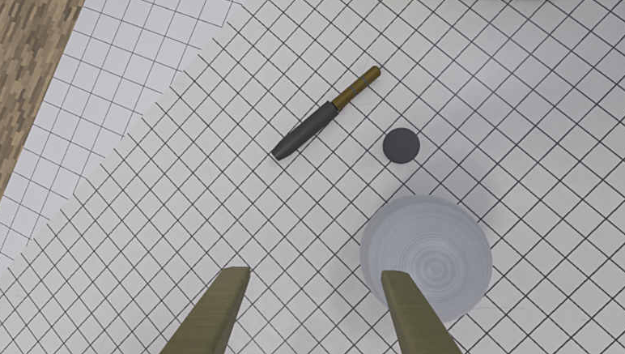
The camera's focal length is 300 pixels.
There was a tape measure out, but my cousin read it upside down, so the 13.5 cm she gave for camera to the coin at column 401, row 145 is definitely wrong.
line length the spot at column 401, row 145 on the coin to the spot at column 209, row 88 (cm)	11.3
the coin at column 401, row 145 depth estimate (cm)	15
